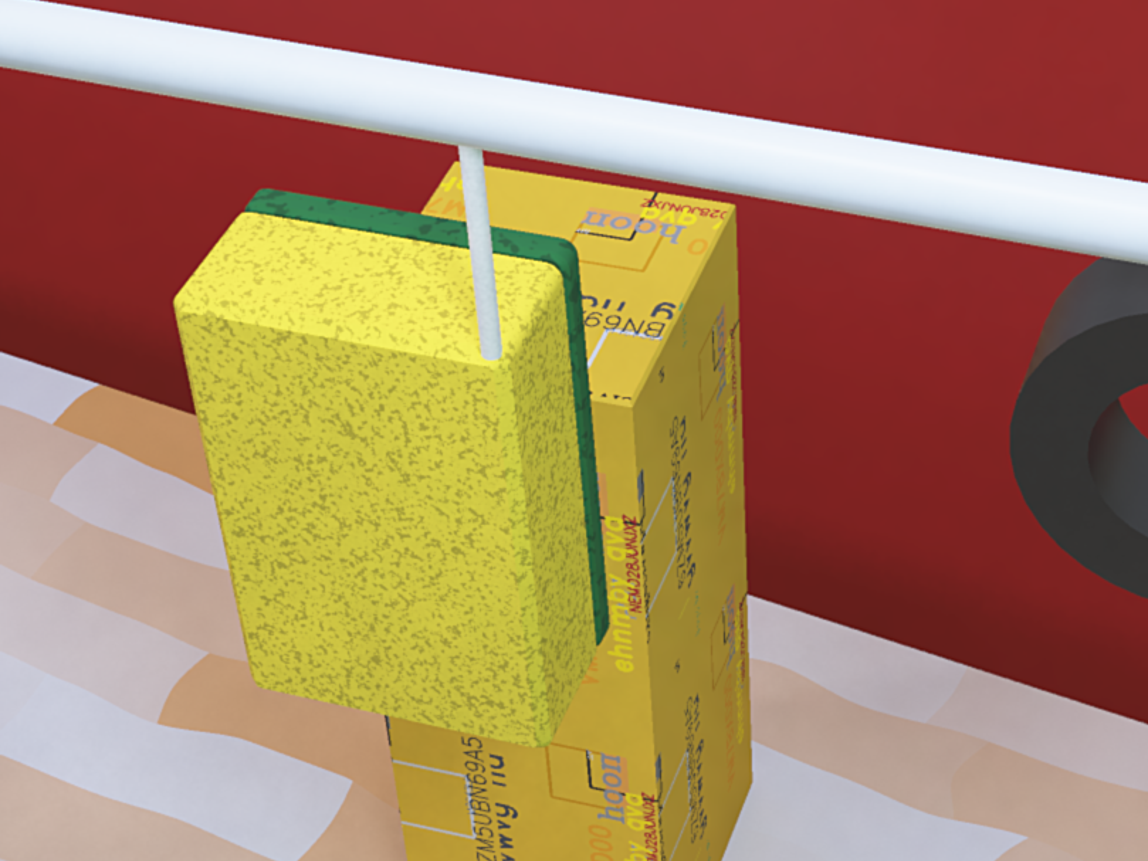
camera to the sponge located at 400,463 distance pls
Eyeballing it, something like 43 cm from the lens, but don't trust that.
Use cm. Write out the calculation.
Physical size: about 6.4 cm
Edge pixels: (212, 484), (593, 451)
Size in the image = sqrt((593 - 212)^2 + (484 - 451)^2) = 382 px
Focal length: about 2710 px
Distance from the camera = focal length * physical size / size in the image = 2710 * 6.4 / 382 = 45.4 cm
